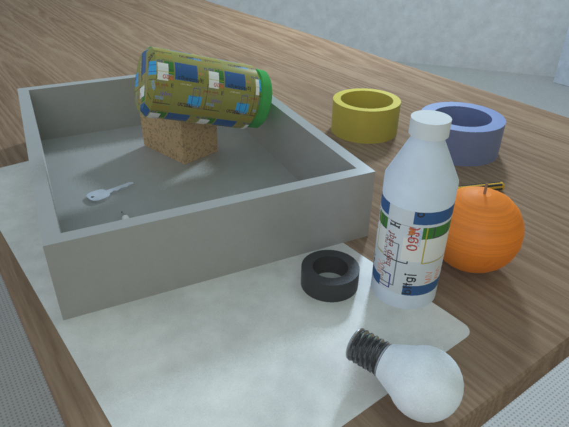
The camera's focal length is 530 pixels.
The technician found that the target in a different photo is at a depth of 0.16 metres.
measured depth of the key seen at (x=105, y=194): 0.6 metres
